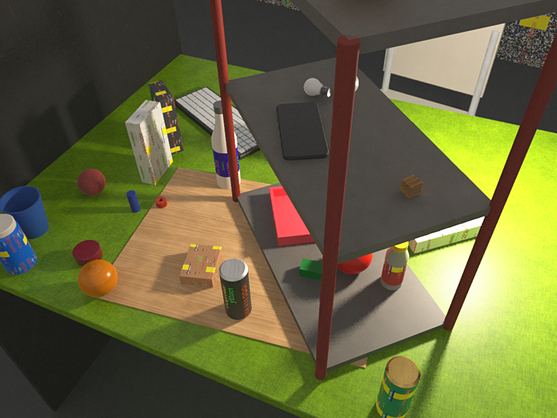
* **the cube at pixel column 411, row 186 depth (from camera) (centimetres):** 73.8
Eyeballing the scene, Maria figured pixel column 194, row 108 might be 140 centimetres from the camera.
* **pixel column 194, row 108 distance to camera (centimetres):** 149.9
